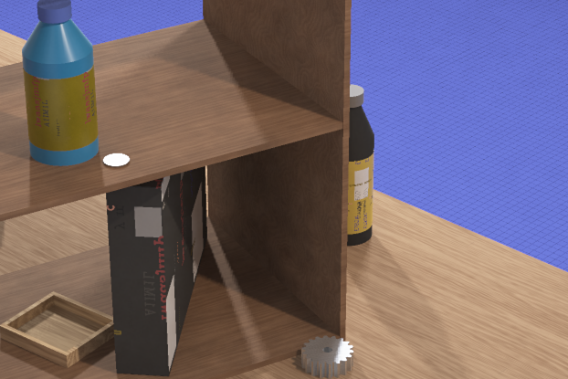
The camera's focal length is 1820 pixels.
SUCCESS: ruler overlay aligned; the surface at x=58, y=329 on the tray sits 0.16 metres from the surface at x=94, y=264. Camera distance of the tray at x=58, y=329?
About 2.18 metres
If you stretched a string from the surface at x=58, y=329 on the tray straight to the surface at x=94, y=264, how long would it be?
0.16 metres
